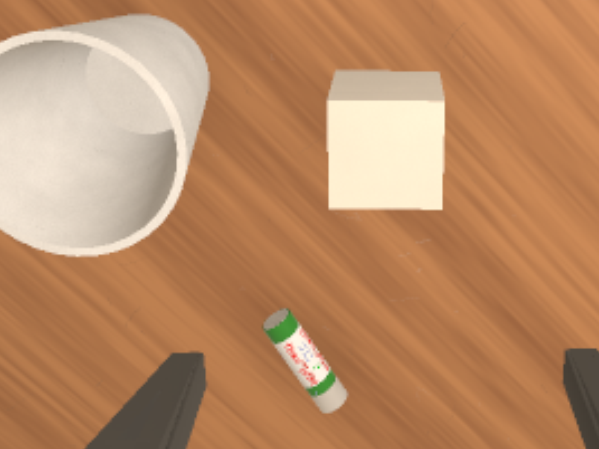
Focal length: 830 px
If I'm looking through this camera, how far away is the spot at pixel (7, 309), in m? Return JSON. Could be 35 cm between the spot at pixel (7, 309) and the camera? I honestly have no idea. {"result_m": 0.398}
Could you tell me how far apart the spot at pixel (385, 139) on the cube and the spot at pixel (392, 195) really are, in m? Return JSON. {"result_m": 0.022}
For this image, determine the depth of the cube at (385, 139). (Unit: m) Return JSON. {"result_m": 0.299}
